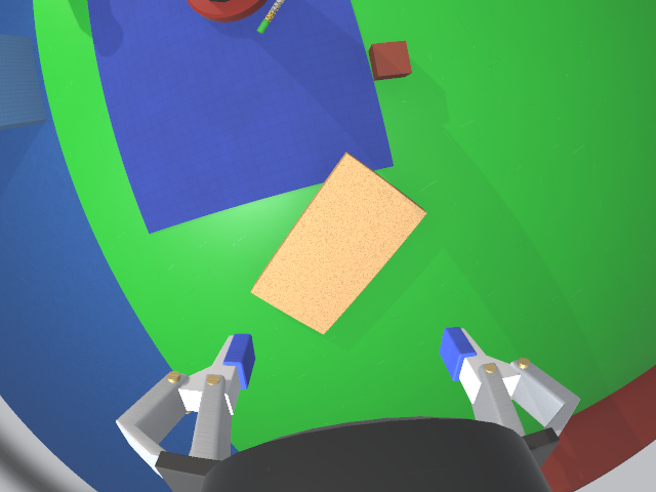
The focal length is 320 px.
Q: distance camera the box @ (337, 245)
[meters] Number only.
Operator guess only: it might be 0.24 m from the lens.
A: 0.312
